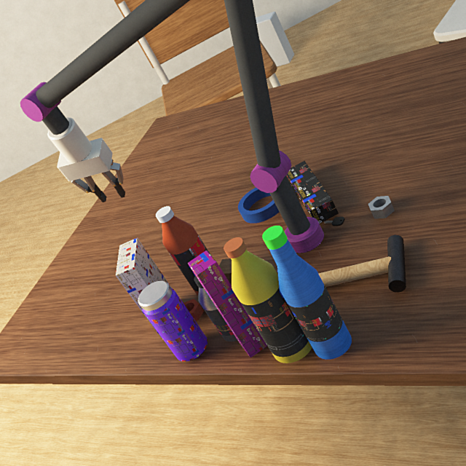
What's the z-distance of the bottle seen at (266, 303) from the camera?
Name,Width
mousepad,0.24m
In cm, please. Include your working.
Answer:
Actual size: about 5.8 cm
Edges: (246, 311), (280, 290)
Size in the image = sqrt((280 - 246)^2 + (311 - 290)^2) = 40 px
Focal length: about 690 px
Depth = focal length * actual size / size in the image = 690 * 5.8 / 40 = 100.0 cm
